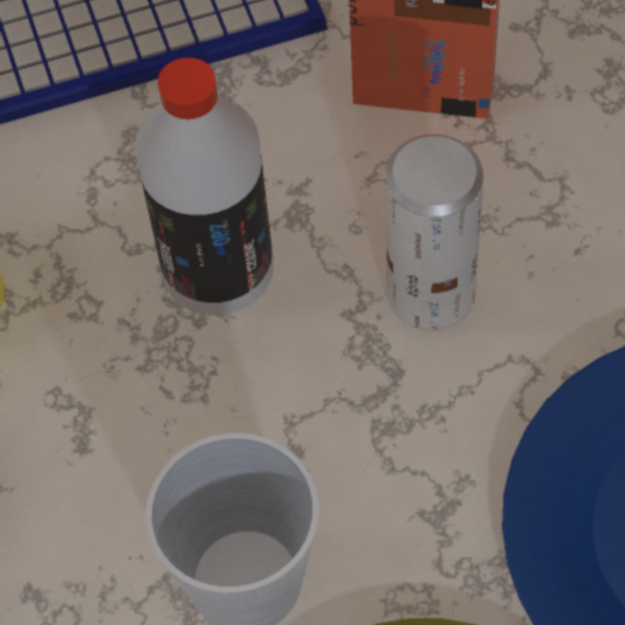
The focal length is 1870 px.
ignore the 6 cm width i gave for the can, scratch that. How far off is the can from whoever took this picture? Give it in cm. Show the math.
Physical size ≈ 5.1 cm
Edges: (387, 232), (479, 232)
Size in the image = 479 − 387 = 92 px
Distance = focal length × physical size ÷ size in the image = 1870 × 5.1 ÷ 92 = 103.7 cm
